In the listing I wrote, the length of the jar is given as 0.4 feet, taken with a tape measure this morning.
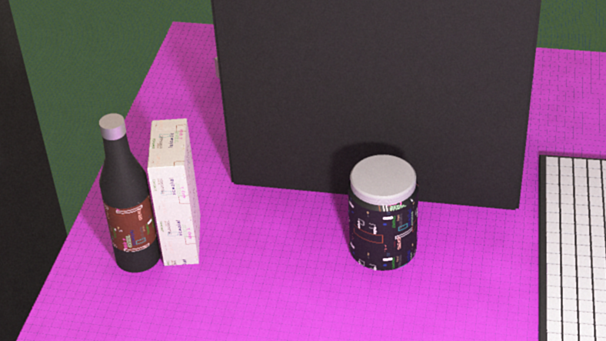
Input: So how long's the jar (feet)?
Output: 0.4
